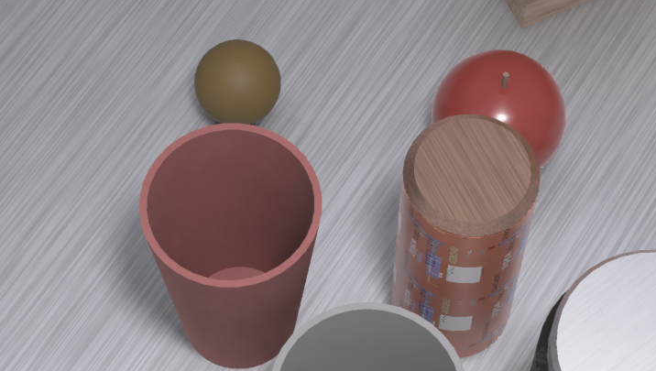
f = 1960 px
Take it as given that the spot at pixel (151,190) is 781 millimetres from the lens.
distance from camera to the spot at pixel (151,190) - 781 millimetres.
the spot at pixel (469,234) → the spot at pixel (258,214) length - 124 millimetres.
